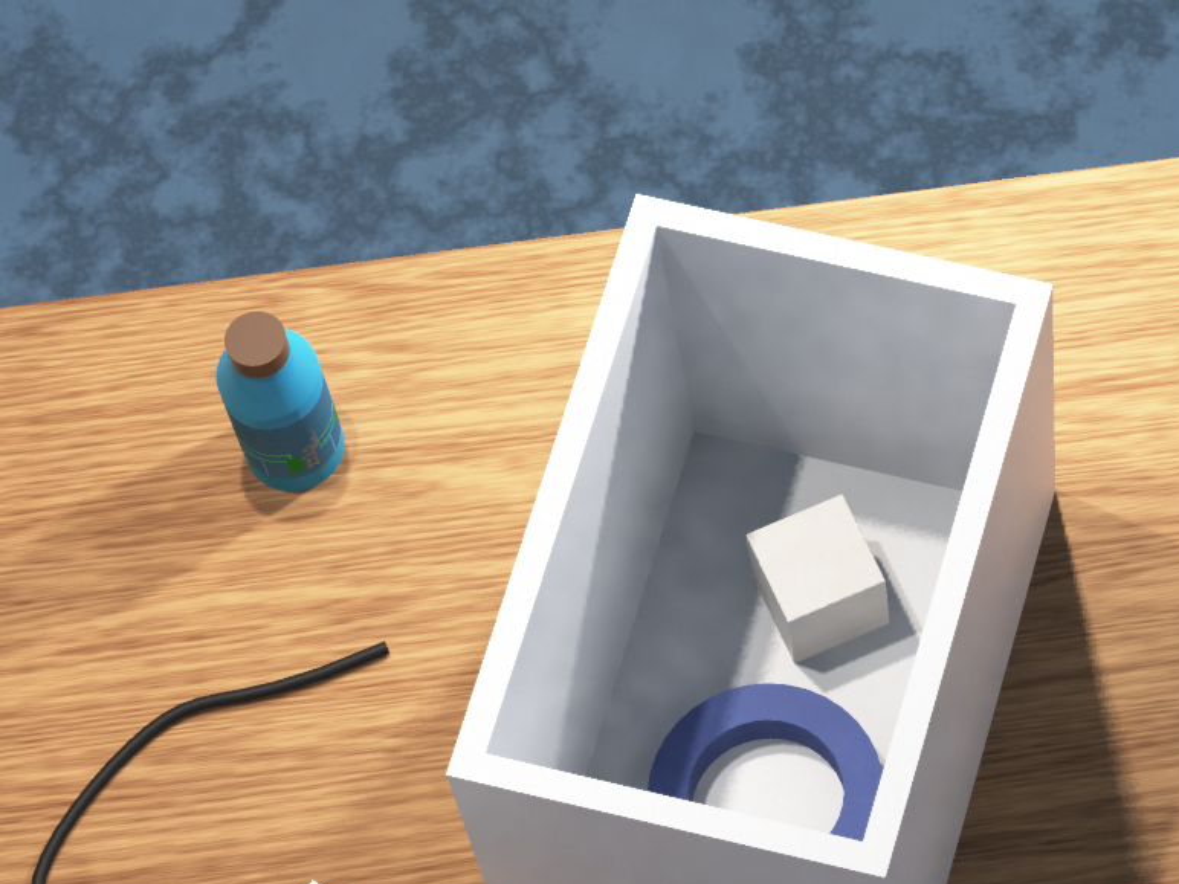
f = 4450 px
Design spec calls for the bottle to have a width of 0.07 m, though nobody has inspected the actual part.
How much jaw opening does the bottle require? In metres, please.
0.05
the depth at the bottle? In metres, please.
2.18
